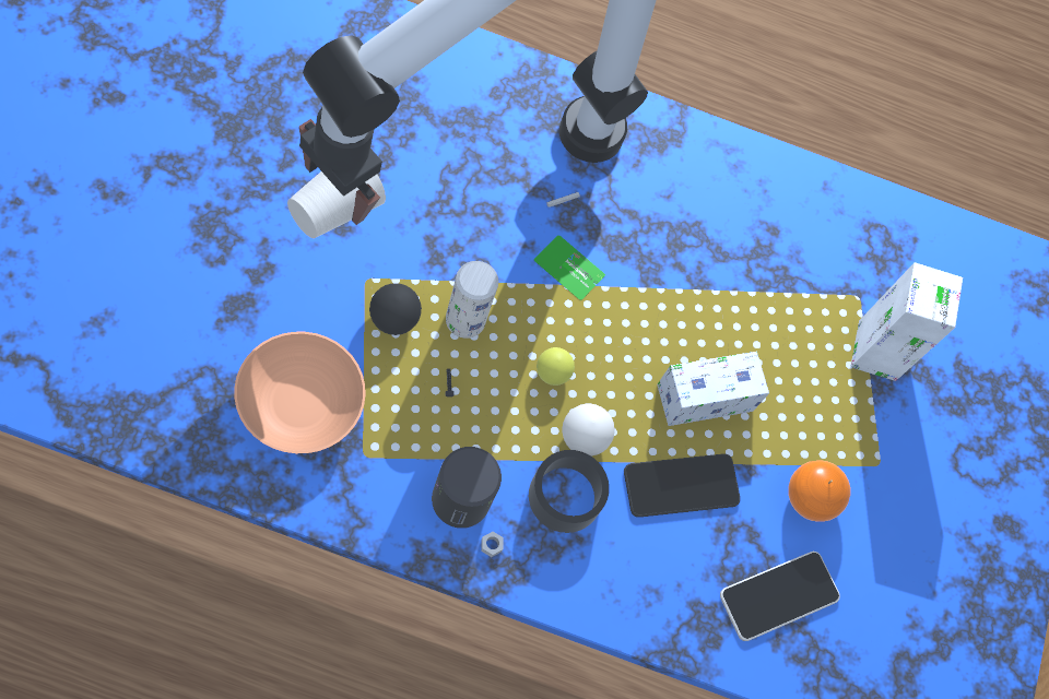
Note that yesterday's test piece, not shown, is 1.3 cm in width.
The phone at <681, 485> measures 7 cm across.
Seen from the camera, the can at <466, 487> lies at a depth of 173 cm.
